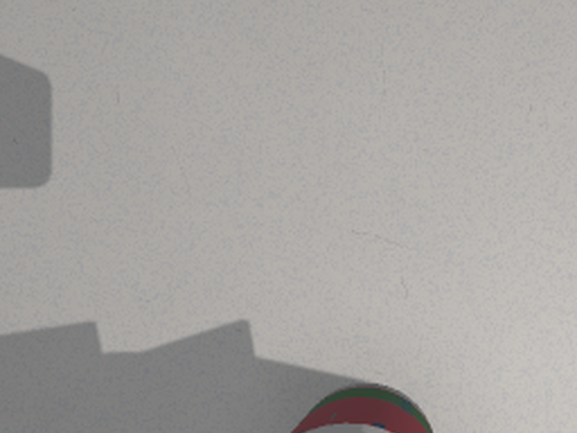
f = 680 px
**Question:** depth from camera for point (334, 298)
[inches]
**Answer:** 11.6 inches

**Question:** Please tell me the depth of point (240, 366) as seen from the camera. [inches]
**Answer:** 11.7 inches

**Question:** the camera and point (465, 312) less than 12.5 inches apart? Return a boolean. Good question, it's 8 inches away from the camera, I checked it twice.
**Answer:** true

